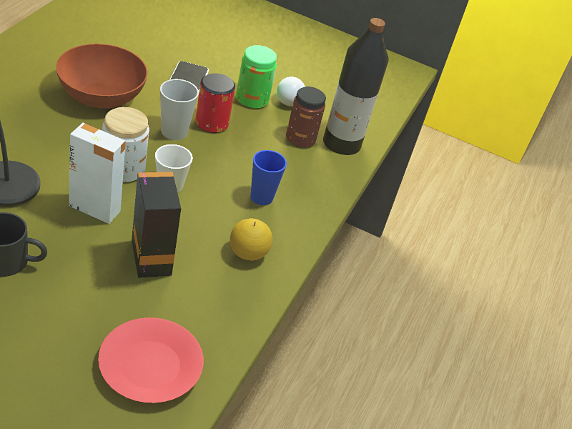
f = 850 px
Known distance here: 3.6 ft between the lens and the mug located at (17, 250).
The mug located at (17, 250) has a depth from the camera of 3.6 ft.
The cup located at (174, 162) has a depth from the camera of 4.3 ft.
